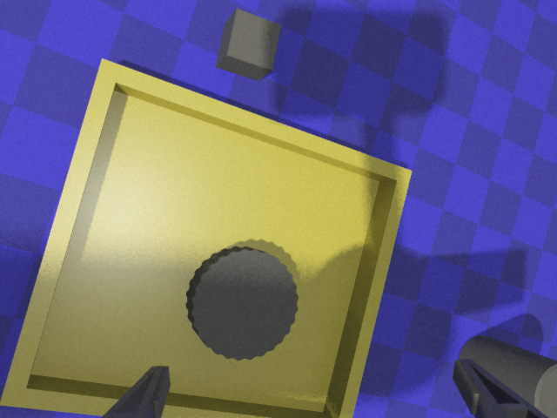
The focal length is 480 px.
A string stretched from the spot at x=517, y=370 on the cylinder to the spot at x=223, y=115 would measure 18.7 centimetres.
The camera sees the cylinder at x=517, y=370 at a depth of 23.8 centimetres.
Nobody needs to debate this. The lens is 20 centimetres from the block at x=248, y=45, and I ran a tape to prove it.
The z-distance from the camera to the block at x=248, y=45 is 20 centimetres.
